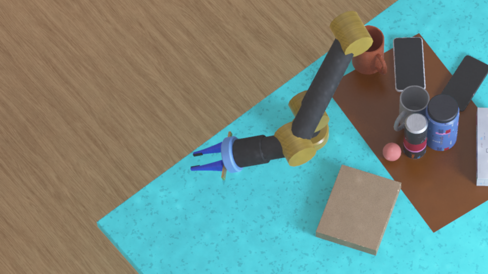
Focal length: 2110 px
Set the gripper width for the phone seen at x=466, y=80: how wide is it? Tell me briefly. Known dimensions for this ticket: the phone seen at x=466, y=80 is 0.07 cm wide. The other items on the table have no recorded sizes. About 0.07 meters, going by the photo. Is 0.07 cm a typo?
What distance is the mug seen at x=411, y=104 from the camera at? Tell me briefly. I'd estimate 4.96 meters.
